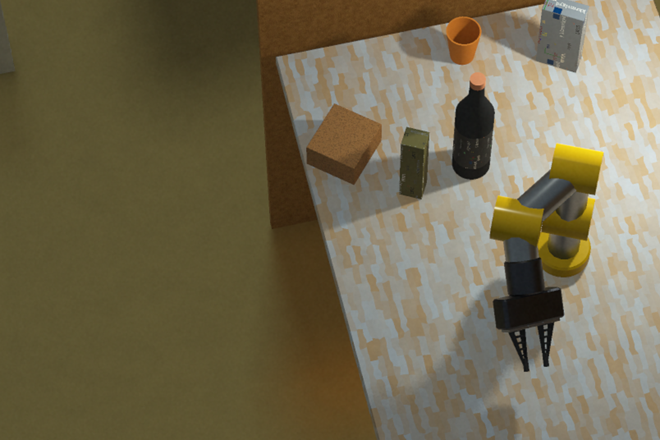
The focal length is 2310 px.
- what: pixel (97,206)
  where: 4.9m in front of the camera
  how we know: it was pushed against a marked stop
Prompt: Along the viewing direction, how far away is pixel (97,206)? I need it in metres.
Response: 4.9m

